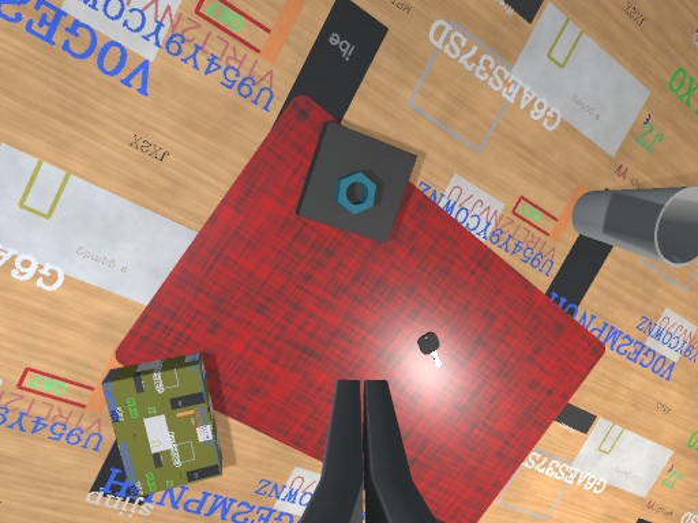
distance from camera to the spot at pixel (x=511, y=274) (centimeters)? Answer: 47.9
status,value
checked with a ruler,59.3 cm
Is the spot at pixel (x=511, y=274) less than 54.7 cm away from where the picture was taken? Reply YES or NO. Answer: NO.
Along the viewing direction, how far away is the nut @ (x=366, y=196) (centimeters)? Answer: 47
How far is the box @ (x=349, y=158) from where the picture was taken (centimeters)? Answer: 47.1
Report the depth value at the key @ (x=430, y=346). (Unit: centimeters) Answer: 58.1
